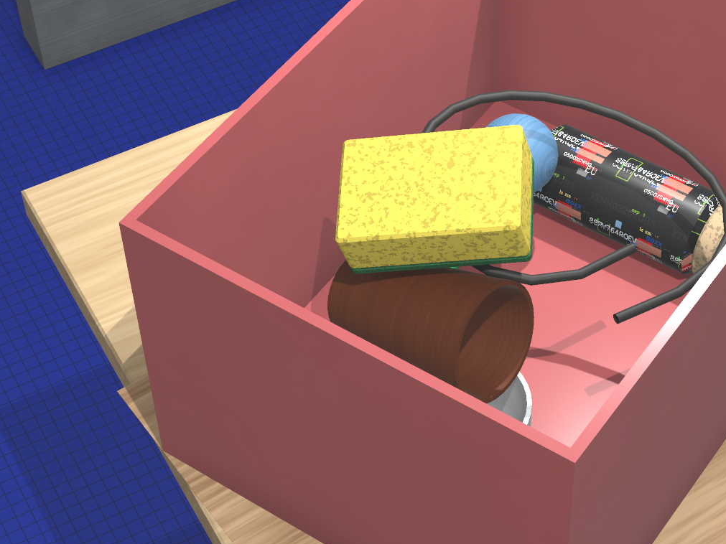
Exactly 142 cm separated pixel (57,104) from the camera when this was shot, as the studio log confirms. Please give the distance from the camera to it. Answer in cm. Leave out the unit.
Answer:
142
